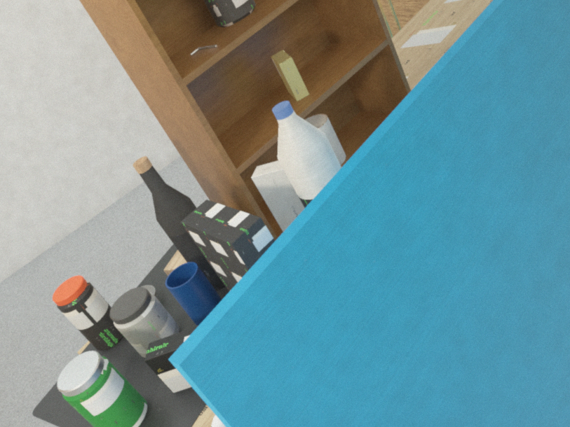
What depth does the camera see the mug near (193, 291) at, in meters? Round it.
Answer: 1.03 m, roughly.
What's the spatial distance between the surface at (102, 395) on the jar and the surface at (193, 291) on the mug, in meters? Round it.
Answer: Just about 0.23 m.
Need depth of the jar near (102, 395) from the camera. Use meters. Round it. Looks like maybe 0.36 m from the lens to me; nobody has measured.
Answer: 0.89 m from the camera.
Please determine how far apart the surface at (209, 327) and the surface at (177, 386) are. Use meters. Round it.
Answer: My estimate is 0.45 m.
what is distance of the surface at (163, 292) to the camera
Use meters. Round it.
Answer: Around 1.25 m.
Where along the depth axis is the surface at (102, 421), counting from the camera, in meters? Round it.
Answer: About 0.91 m from the camera.
